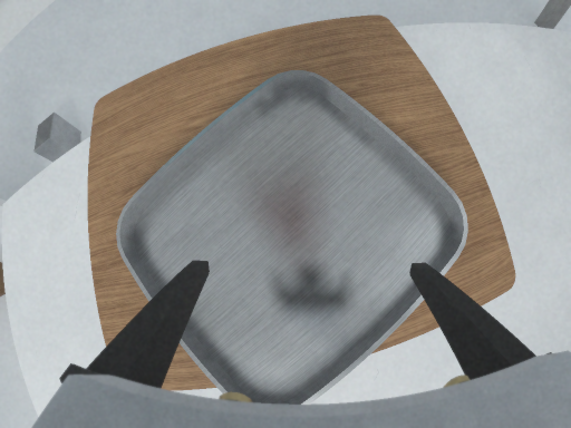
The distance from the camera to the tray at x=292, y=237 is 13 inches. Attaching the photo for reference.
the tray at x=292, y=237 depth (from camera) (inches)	13
